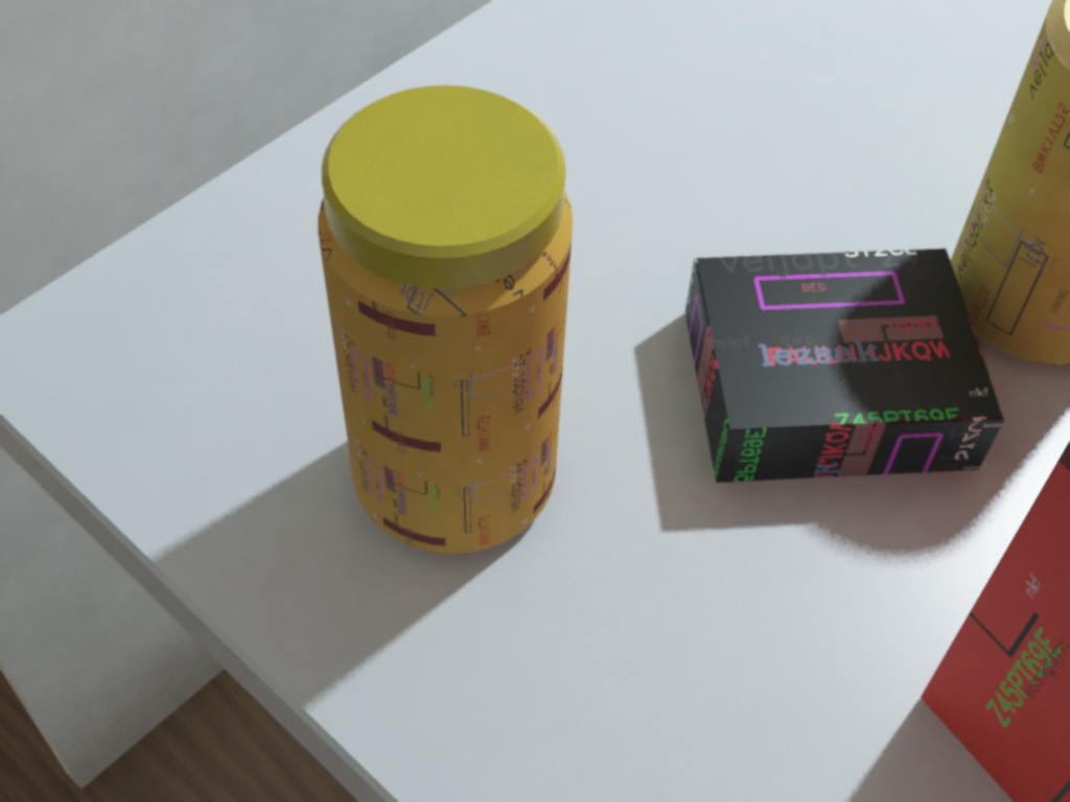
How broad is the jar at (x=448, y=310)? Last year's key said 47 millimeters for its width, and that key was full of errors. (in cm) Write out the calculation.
Depth ≈ 36.8 cm
Edges: (329, 311), (565, 326)
Size in pixels = sqrt((565 - 329)^2 + (326 - 311)^2) = 236 px
Focal length ≈ 1400 px
True size = depth * size in pixels / focal length = 36.8 * 236 / 1400 = 6.2 cm
